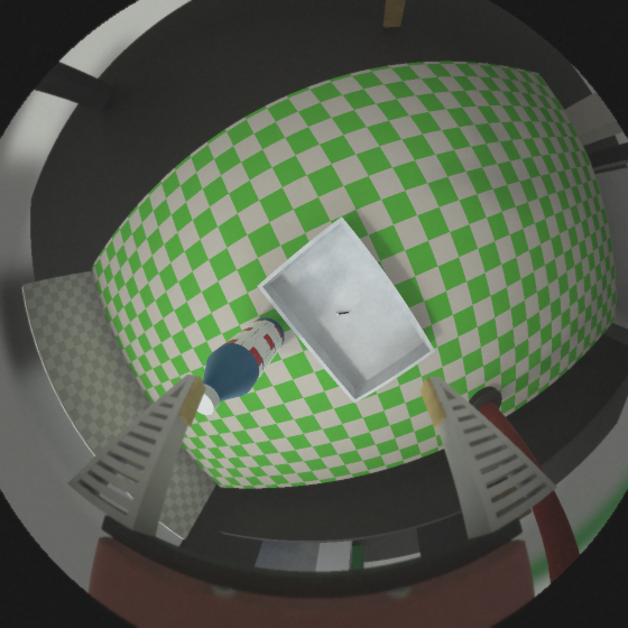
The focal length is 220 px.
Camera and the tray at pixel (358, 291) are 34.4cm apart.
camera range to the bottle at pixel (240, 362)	23.4cm
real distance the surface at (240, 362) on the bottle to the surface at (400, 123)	44.6cm
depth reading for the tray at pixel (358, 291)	34.4cm
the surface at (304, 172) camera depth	31.1cm
